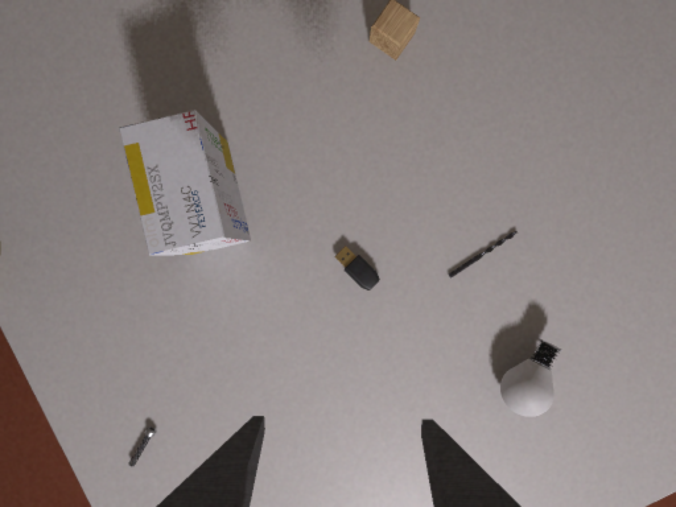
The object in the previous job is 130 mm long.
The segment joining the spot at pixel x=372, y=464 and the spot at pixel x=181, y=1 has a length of 385 mm.
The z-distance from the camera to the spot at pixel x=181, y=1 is 332 mm.
